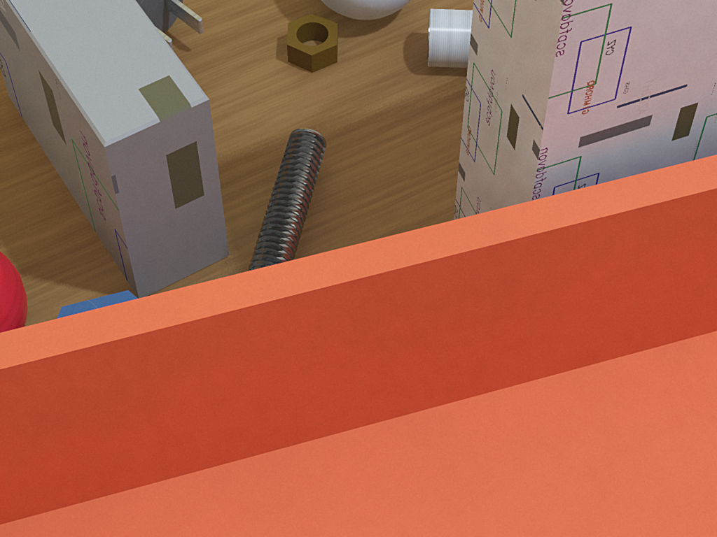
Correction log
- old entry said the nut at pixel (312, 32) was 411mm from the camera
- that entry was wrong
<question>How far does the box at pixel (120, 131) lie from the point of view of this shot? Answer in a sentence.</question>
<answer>The distance between the lens and the box at pixel (120, 131) is 363mm.</answer>
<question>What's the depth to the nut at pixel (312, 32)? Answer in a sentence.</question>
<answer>The camera sees the nut at pixel (312, 32) at a depth of 474mm.</answer>
